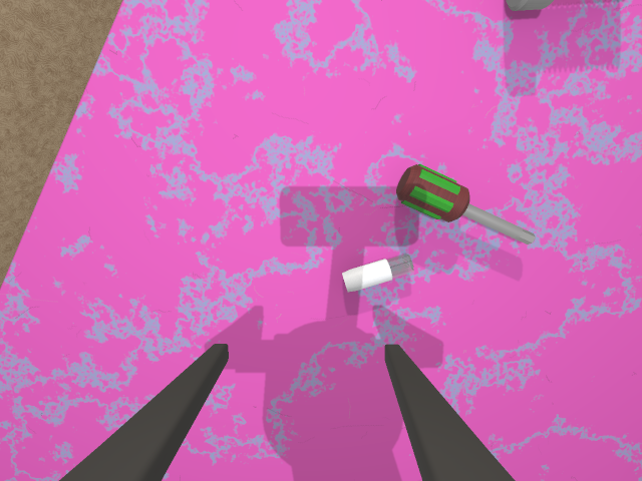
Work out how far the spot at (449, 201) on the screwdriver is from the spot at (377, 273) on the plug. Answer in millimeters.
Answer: 62
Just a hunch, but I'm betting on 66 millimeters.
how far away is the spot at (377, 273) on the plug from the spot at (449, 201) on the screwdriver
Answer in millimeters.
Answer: 62
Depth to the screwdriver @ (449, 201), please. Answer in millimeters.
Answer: 187
